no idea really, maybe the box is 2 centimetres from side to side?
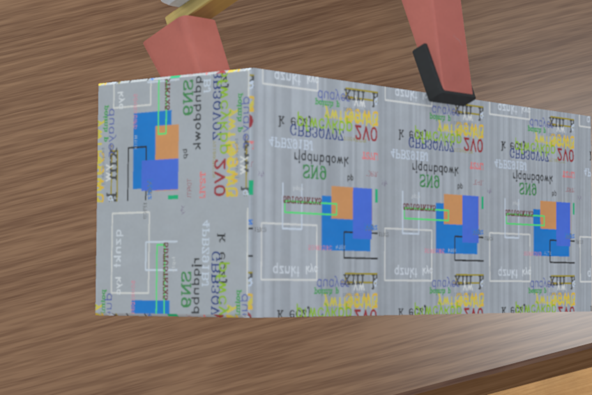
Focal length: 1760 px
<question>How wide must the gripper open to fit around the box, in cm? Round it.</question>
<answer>8 centimetres</answer>
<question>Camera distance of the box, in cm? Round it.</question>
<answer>56 centimetres</answer>
